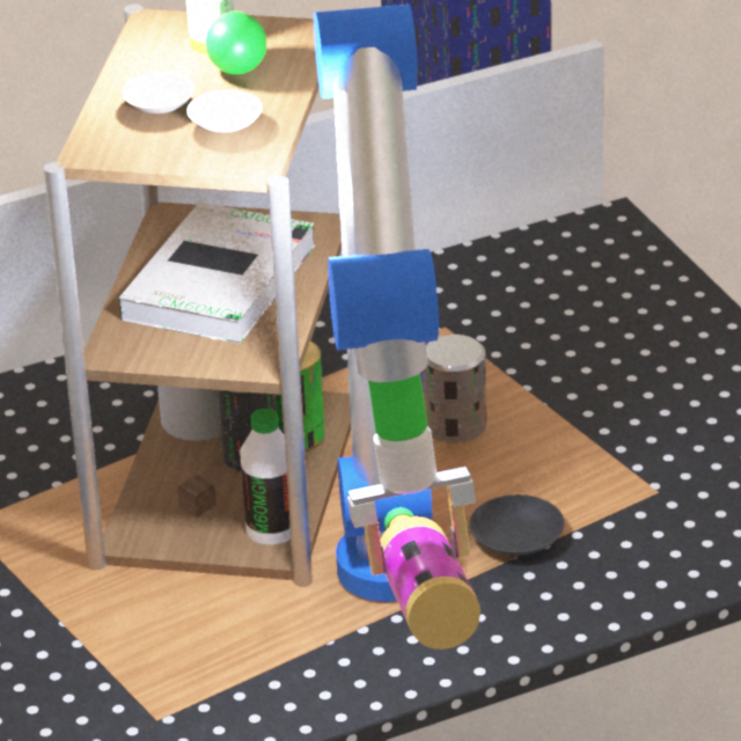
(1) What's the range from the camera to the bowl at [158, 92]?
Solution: ~11.4 ft
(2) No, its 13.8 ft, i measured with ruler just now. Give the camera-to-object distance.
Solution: 13.8 ft
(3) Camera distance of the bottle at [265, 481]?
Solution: ~14.3 ft
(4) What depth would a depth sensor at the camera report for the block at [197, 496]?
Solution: ~14.6 ft
